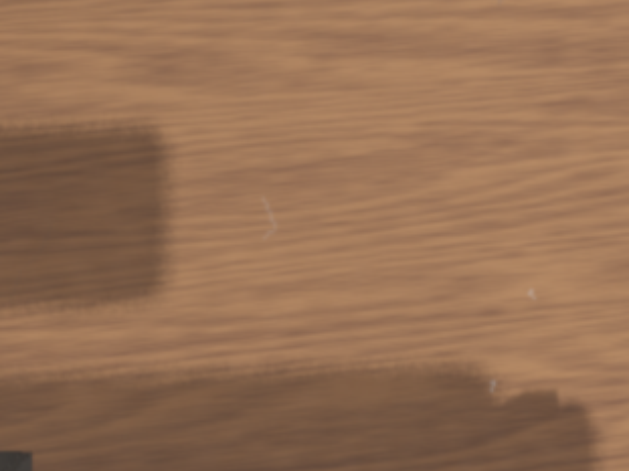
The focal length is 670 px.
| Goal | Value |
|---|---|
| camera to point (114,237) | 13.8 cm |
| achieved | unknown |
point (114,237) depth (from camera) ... 14.4 cm
